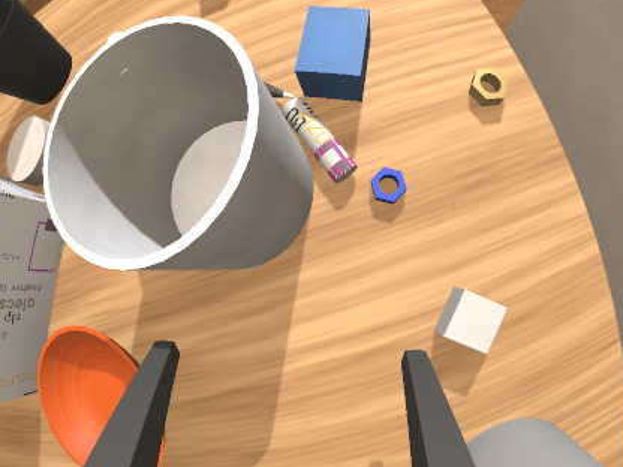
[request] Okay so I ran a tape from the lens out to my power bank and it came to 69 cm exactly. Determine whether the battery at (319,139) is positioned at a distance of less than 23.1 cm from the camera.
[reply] yes
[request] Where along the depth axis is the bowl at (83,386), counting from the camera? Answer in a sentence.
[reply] Its depth is about 20.1 cm.
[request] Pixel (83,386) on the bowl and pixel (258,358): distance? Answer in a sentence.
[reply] It comes to 13.4 cm.
